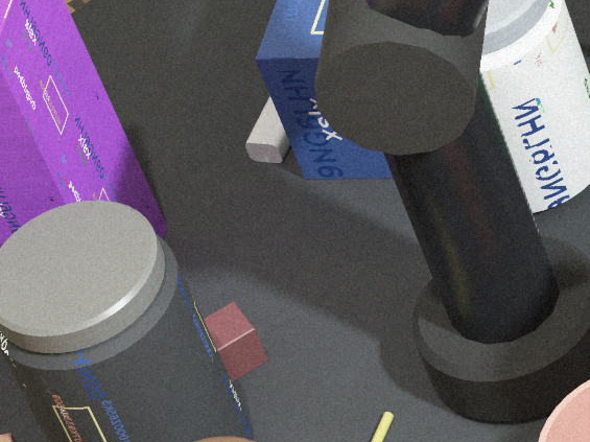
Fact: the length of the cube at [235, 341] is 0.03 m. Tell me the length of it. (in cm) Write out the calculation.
Actual size ≈ 3.0 cm (from the question)
So the length is 3.0 cm.
